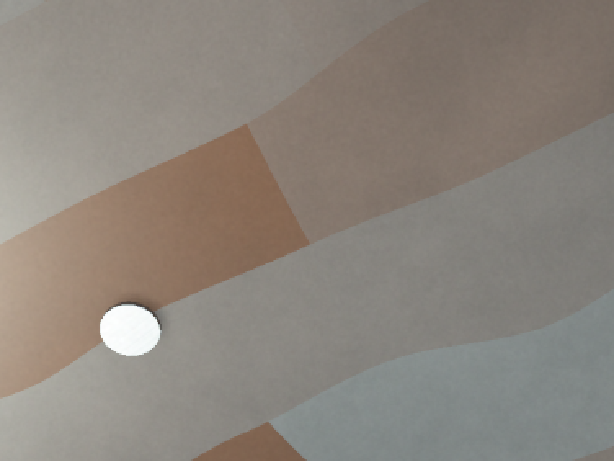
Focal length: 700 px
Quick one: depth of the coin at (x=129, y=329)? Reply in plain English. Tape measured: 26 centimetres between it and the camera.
According to the information above, 26 centimetres.

